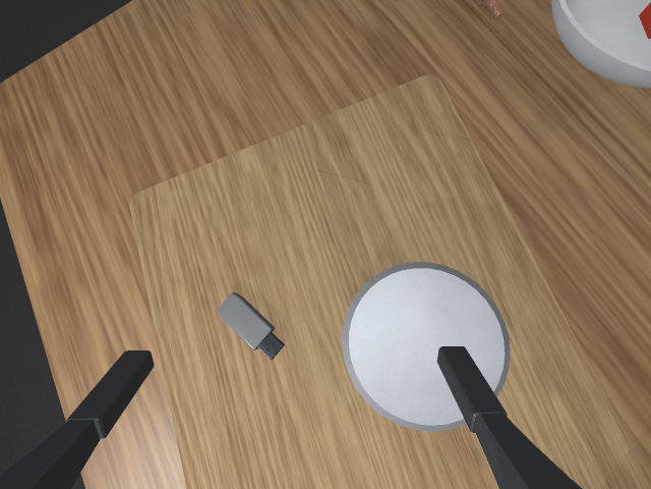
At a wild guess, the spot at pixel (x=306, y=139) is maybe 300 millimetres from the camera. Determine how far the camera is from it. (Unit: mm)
236 millimetres.

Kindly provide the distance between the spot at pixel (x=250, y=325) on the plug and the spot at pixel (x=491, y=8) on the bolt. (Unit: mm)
279 millimetres.

